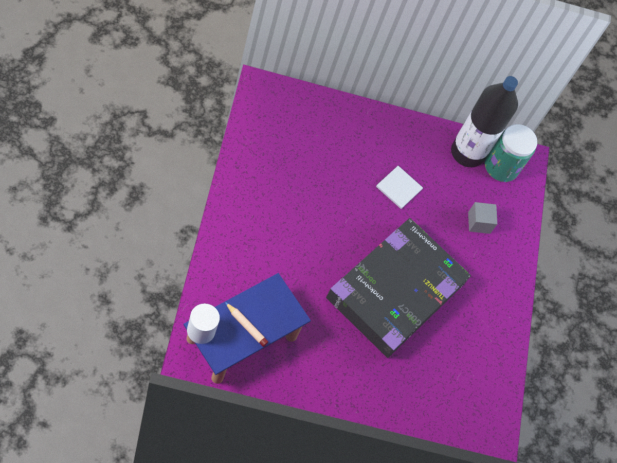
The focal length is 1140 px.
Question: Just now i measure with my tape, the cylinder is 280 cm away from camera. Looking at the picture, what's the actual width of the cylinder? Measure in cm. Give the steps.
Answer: Depth ≈ 280.0 cm, as given
Edge pixels: (189, 319), (216, 328)
Size in the image = √((216 − 189)² + (328 − 319)²) = 28 px
Real size = depth × size in the image ÷ focal length = 280.0 × 28 ÷ 1140 = 6.9 cm
